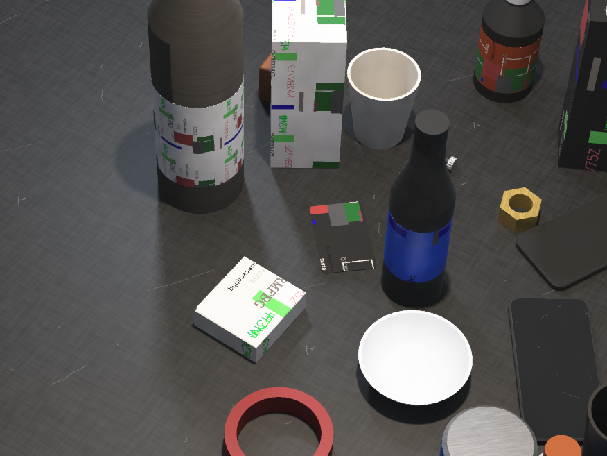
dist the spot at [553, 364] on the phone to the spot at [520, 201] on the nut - 0.7 ft.
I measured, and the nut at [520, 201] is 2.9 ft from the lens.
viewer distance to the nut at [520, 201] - 2.9 ft.
